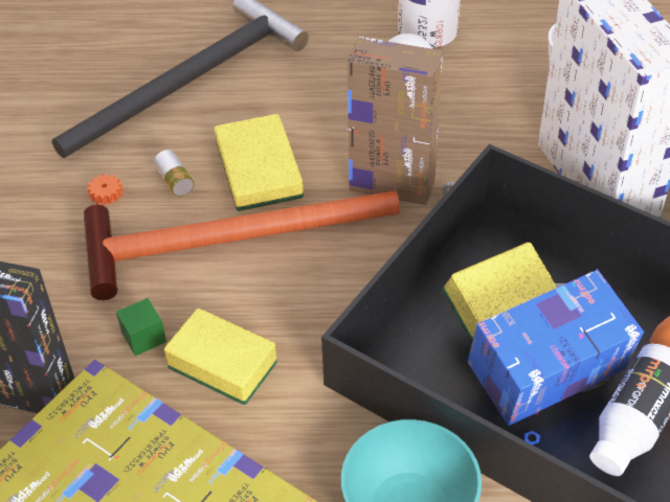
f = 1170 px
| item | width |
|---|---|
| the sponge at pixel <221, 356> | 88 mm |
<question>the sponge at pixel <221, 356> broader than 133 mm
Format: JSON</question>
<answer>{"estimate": false}</answer>
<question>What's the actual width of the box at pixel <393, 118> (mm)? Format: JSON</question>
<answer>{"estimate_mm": 126}</answer>
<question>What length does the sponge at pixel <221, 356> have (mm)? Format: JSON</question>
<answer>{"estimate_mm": 130}</answer>
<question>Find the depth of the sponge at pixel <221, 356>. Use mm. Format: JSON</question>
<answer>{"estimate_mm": 1502}</answer>
